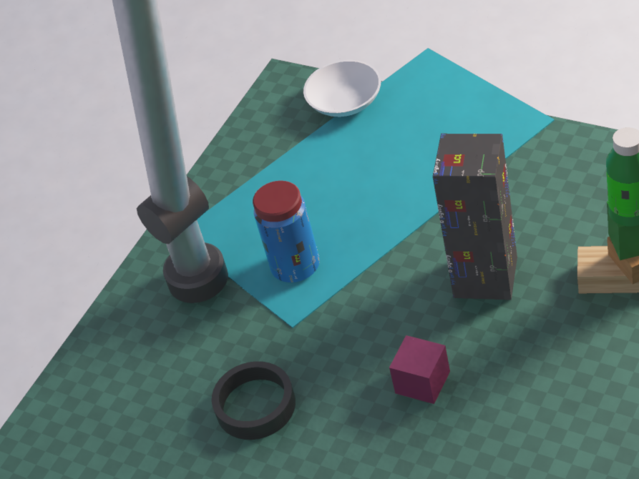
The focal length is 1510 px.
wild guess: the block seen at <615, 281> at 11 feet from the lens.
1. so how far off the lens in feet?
Its depth is about 5.7 feet.
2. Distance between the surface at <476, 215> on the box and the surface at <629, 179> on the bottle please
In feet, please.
Just about 0.6 feet.
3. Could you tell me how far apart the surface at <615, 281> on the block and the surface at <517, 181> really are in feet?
Around 0.7 feet.
